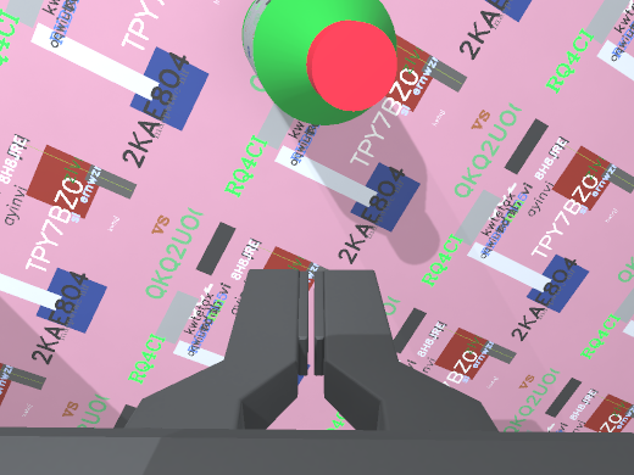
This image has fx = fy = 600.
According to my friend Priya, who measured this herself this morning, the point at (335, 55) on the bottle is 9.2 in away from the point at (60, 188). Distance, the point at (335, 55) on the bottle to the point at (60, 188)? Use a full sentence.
The straight-line distance between the point at (335, 55) on the bottle and the point at (60, 188) is 9.2 in.

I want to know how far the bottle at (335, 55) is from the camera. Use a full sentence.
The z-distance from the camera to the bottle at (335, 55) is 7.6 in.

